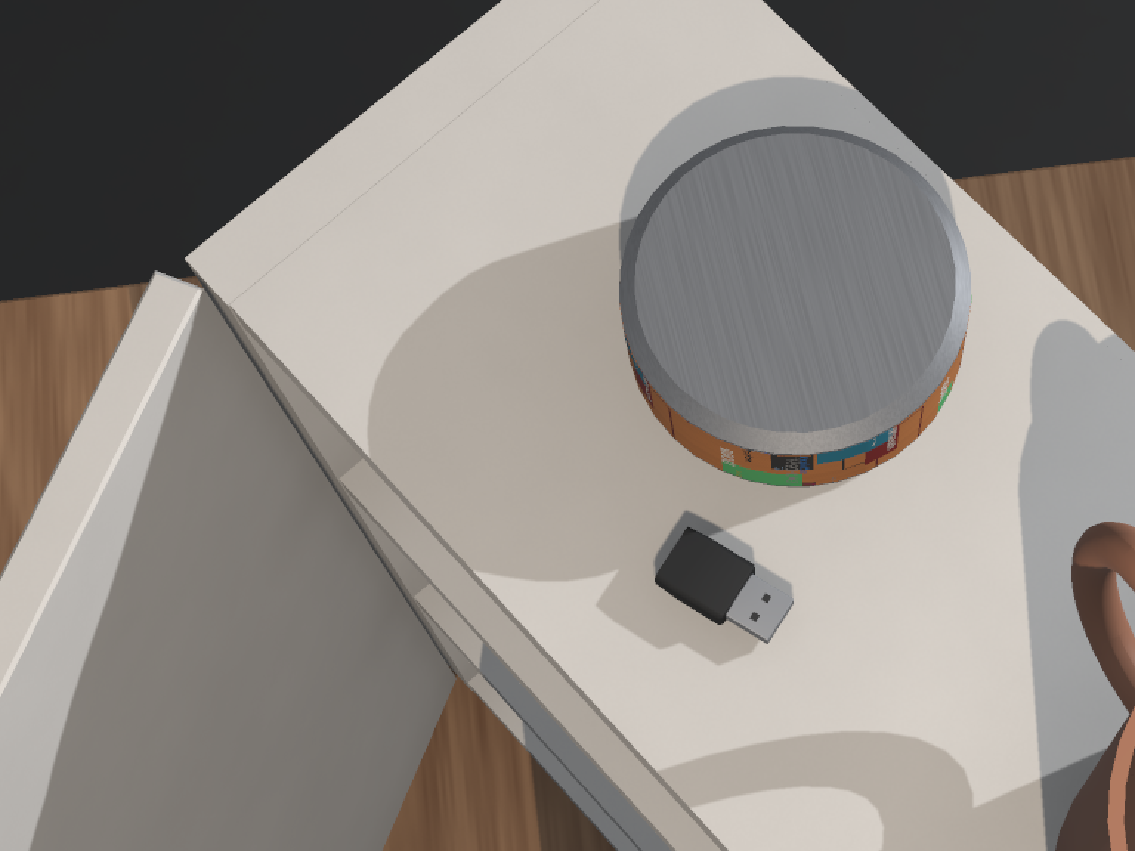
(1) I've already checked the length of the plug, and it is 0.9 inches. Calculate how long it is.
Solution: 0.9 inches.
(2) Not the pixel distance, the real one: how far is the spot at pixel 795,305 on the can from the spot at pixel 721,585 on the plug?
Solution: 2 inches.
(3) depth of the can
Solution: 16.5 inches.
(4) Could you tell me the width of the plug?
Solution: 0.5 inches.
